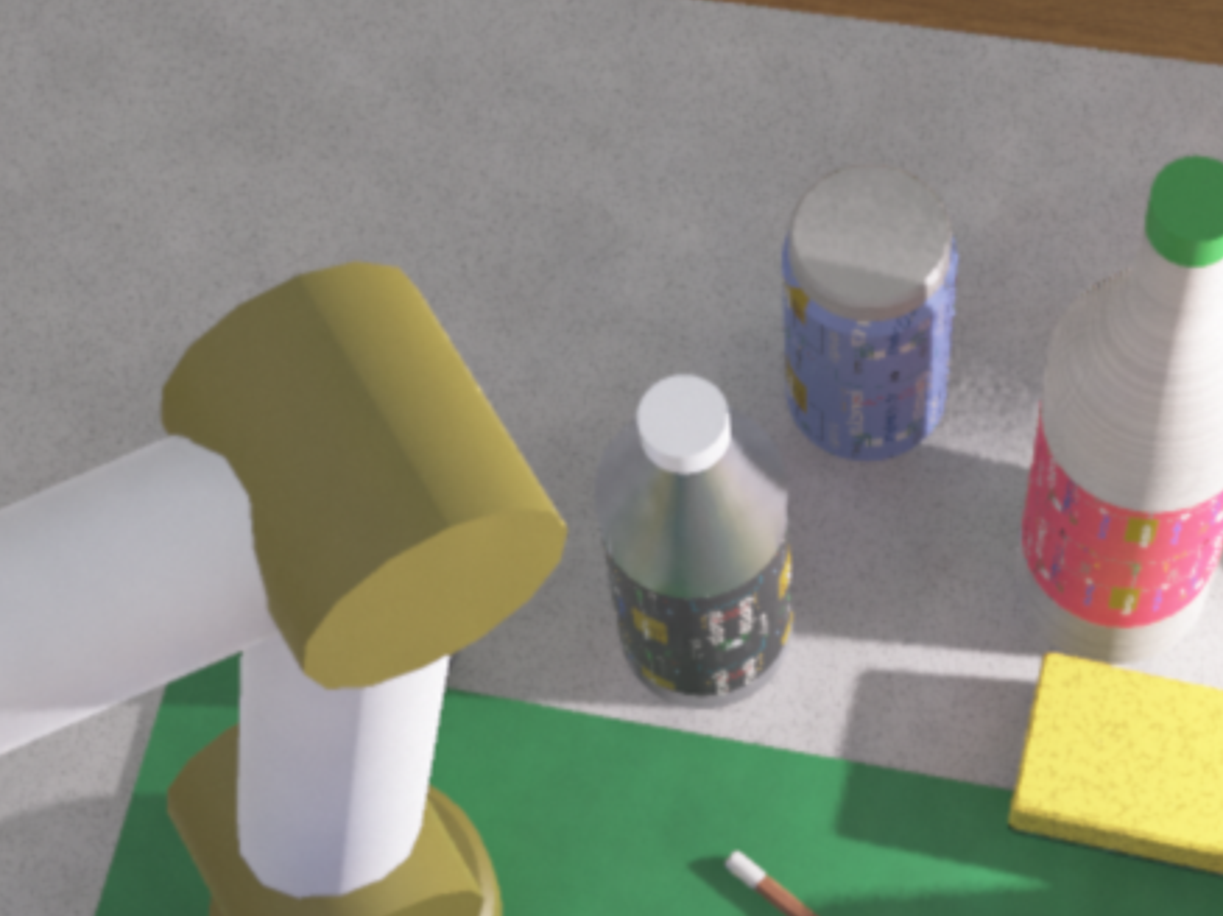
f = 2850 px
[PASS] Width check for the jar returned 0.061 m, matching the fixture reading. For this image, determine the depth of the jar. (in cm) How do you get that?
Real size = 6.1 cm (from the question)
Edges: (786, 312), (950, 312)
Size in pixels = 950 - 786 = 164 px
Distance from the camera = focal length * real size / size in pixels = 2850 * 6.1 / 164 = 106.0 cm
